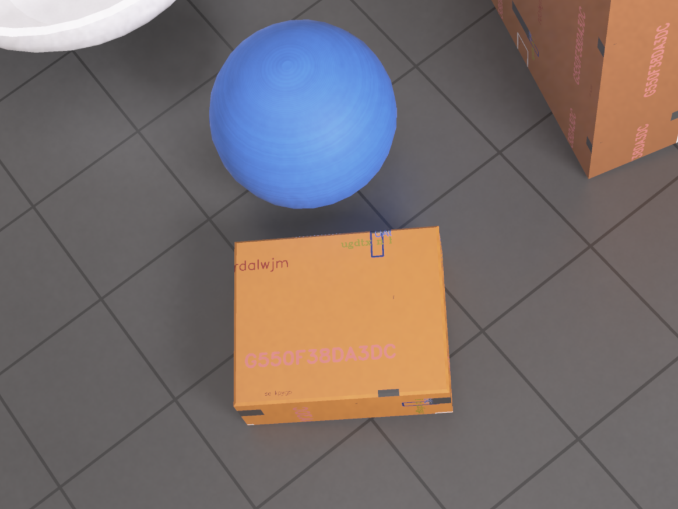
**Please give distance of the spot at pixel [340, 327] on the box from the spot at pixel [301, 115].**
61 millimetres.

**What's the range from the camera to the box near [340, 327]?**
350 millimetres.

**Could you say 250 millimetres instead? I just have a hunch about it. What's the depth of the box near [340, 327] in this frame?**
350 millimetres.

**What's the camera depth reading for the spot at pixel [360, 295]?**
353 millimetres.

